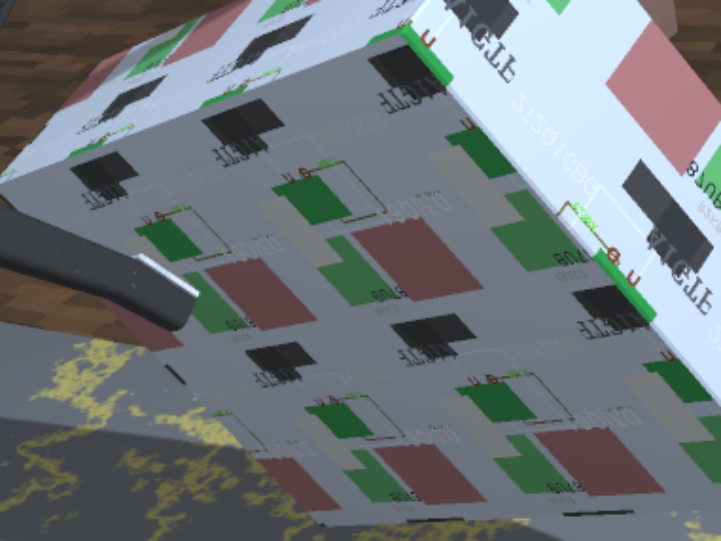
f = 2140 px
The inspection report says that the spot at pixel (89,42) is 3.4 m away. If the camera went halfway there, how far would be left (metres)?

It works out to 1.7 m.

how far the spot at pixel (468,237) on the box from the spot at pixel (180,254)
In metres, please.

0.127 m

